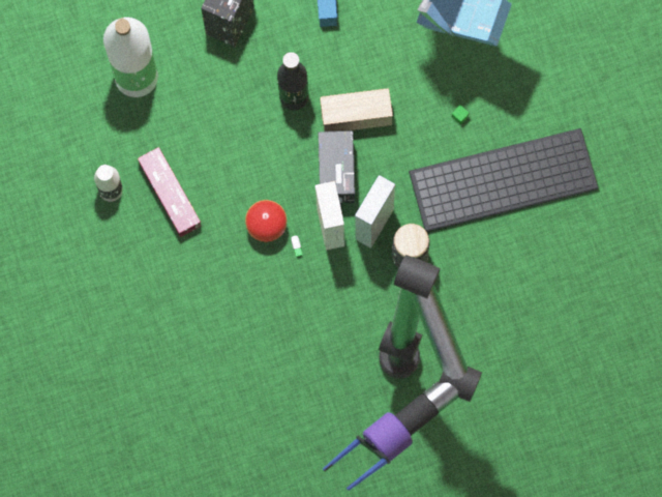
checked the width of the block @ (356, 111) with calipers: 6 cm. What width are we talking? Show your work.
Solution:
True size ~ 6.0 cm (given)
No estimate is needed, so the answer is 6.0 cm.
